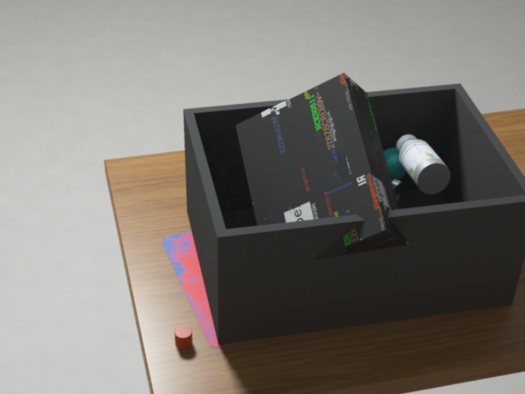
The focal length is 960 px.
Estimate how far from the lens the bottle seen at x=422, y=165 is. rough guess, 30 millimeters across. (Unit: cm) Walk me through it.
True span ≈ 4.3 cm
Opposite edges: (408, 174), (435, 152)
Apparent span = sqrt((435 - 408)^2 + (174 - 152)^2) = 35 px
Distance = focal length * true span / apparent span = 960 * 4.3 / 35 = 117.9 cm
